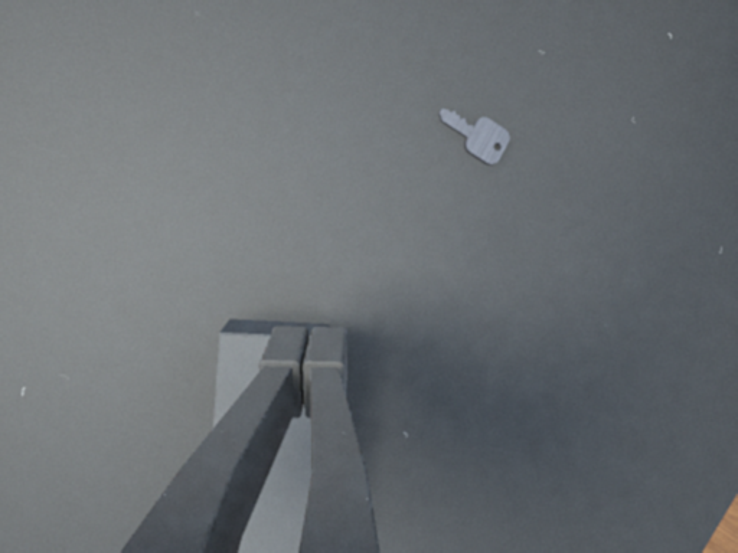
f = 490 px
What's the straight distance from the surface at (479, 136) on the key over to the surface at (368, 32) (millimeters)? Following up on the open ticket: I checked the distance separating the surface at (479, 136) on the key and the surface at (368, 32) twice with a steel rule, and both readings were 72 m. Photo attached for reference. I think there's been a mix-up: it looks like 72 millimetres, not 72 m.
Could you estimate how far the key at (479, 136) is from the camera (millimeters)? 242 millimetres
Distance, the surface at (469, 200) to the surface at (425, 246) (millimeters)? 32 millimetres
